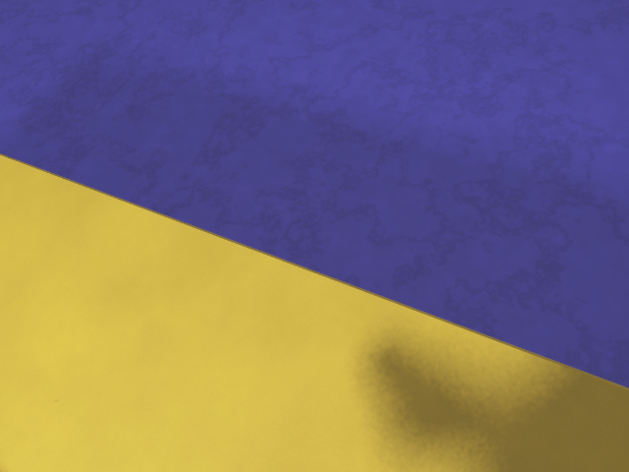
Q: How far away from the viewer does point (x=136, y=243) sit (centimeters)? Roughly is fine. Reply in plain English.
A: In camera coordinates, point (x=136, y=243) has a depth of 30 centimeters.
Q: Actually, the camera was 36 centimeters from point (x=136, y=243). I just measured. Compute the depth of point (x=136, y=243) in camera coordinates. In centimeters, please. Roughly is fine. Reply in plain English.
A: The depth of point (x=136, y=243) is 36 centimeters.
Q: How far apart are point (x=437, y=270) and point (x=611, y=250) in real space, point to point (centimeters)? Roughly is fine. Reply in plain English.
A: Point (x=437, y=270) and point (x=611, y=250) are 44 centimeters apart.
